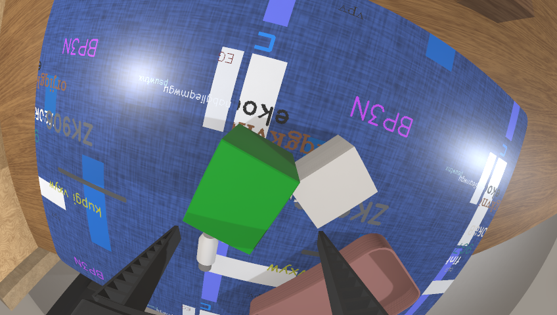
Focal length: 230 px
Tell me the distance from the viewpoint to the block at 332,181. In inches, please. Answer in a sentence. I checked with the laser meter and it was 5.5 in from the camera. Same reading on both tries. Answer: The depth is 5.5 in.
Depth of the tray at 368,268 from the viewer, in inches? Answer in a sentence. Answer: The camera is 8.2 in from the tray at 368,268.
